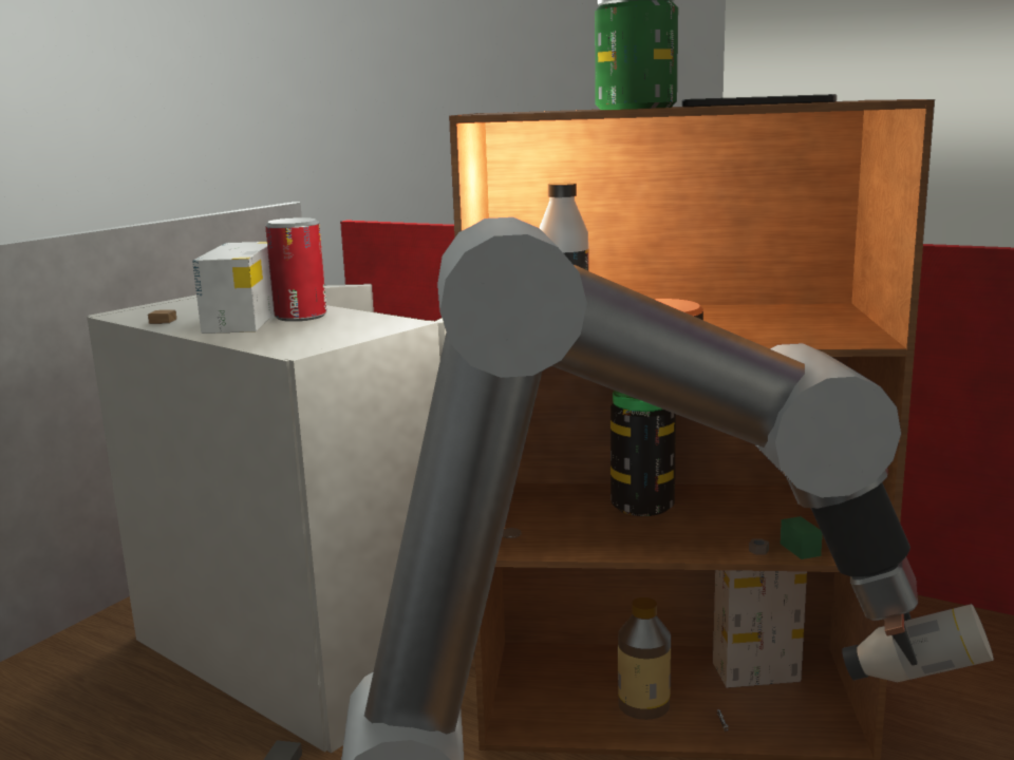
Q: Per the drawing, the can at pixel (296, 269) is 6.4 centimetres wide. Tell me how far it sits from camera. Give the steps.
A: Real size = 6.4 cm (as stated)
Edges: (270, 271), (322, 267)
Apparent size = sqrt((322 - 270)^2 + (271 - 267)^2) = 52 px
Focal length: about 980 px
Depth = focal length * real size / apparent size = 980 * 6.4 / 52 = 120.6 cm
